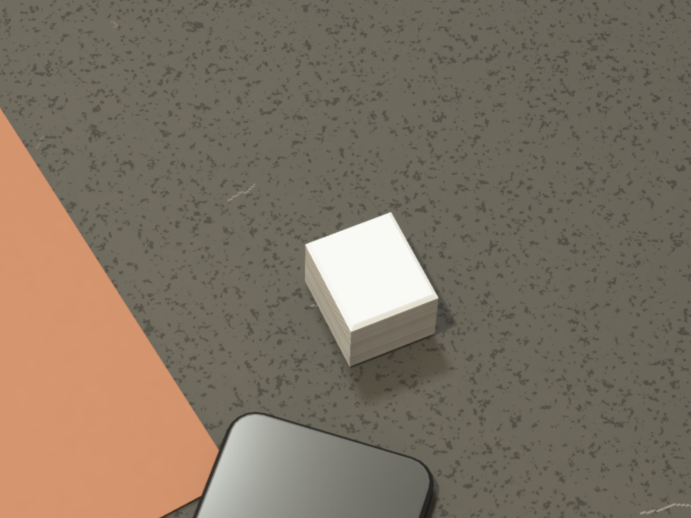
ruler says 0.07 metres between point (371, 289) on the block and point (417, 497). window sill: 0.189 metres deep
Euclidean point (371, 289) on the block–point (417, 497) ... 0.07 metres.
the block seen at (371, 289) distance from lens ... 0.737 metres.
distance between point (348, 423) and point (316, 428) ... 0.014 metres.
